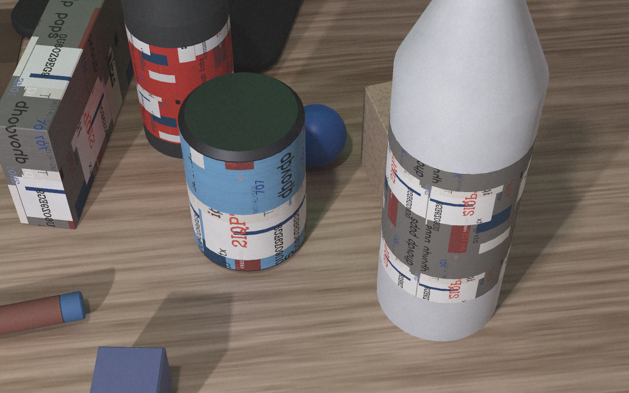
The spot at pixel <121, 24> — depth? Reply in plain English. Its depth is about 725 millimetres.
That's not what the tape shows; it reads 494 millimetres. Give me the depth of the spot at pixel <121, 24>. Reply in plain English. That's given as 494 millimetres.
